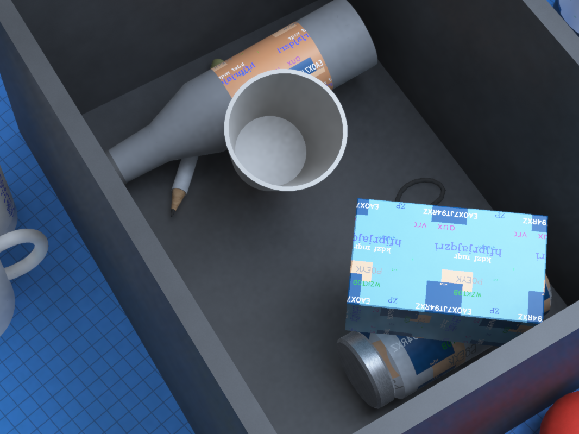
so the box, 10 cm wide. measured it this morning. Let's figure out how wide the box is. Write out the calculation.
Actual size = 10.0 cm (given)
Answer: 10.0 cm
